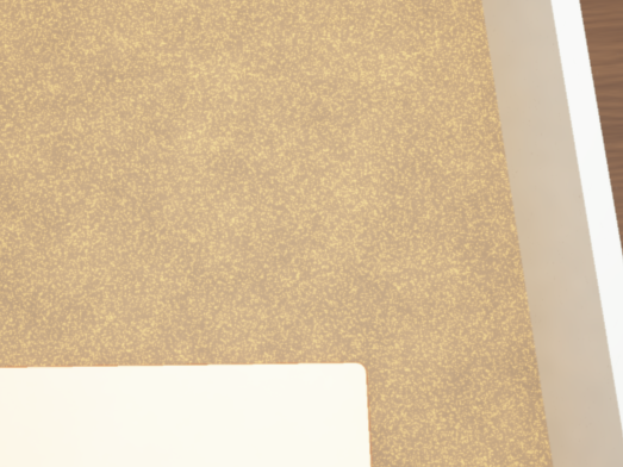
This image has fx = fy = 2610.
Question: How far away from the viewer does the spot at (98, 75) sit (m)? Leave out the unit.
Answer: 2.2

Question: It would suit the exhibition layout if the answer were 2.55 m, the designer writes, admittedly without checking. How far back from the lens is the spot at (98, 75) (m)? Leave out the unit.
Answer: 2.2

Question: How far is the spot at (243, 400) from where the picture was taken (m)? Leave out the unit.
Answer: 2.08

